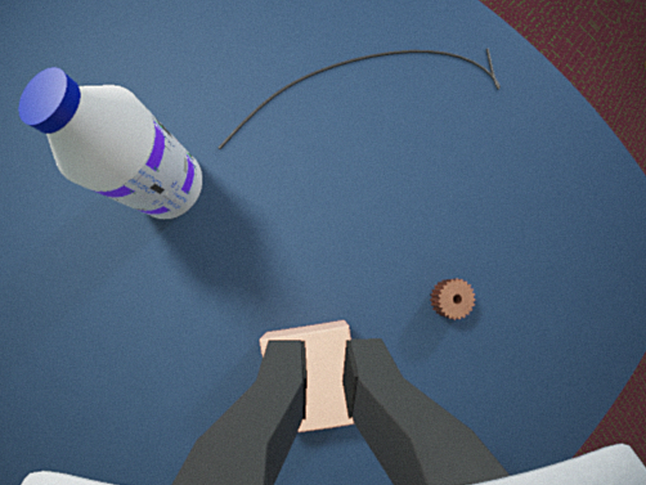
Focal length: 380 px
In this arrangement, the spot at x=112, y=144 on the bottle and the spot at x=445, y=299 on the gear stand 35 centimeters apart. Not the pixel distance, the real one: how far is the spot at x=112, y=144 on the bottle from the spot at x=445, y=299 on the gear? Using the given value, 35 centimeters.
